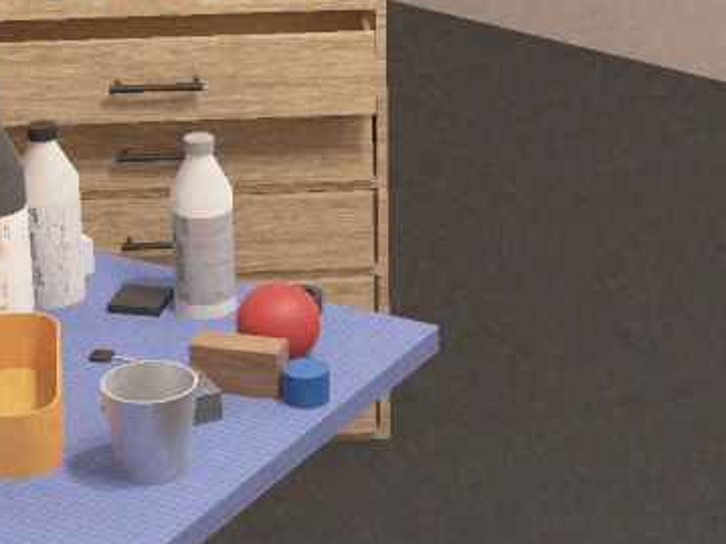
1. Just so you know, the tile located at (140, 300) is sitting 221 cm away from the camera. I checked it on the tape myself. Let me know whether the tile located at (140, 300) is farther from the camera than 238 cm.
No
